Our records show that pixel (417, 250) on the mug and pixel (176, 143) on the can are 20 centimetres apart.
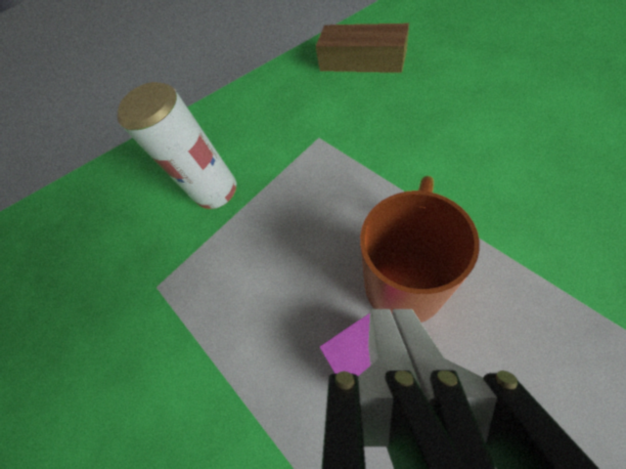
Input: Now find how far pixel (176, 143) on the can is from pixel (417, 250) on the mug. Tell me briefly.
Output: It comes to 20 centimetres.
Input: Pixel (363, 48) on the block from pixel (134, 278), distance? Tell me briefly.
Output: I get 32.8 centimetres.
